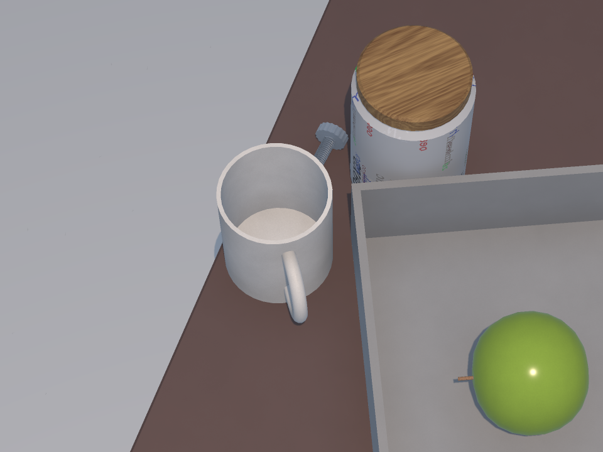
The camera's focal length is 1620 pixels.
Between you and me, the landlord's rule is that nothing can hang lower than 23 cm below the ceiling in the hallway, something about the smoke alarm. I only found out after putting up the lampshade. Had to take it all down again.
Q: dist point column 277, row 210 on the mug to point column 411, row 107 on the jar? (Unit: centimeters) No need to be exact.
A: 16
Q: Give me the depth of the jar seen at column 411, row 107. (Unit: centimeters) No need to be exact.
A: 107
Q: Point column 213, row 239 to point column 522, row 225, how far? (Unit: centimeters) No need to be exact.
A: 76
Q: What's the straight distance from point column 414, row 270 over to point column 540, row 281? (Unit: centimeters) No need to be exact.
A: 9
